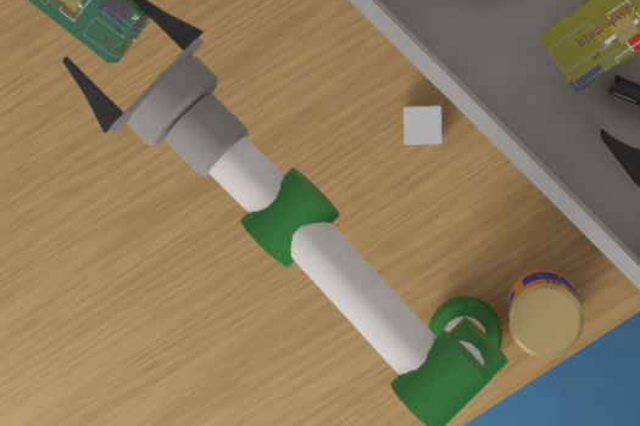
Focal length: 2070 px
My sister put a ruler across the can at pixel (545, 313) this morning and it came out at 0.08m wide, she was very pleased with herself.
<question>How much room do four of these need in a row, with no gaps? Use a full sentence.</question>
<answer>That would be 0.32m.</answer>
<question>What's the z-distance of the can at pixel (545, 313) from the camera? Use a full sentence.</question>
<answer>Measured from the camera, the can at pixel (545, 313) is 2.27m away.</answer>
